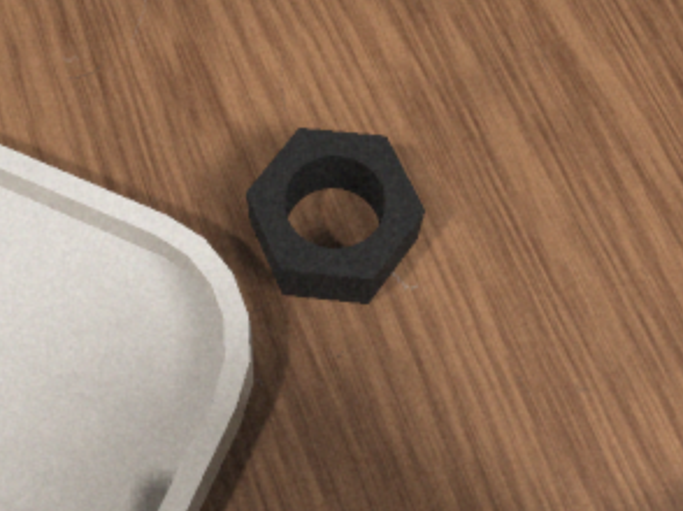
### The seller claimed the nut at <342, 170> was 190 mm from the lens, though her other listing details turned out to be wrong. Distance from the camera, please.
About 226 mm

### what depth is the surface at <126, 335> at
About 219 mm

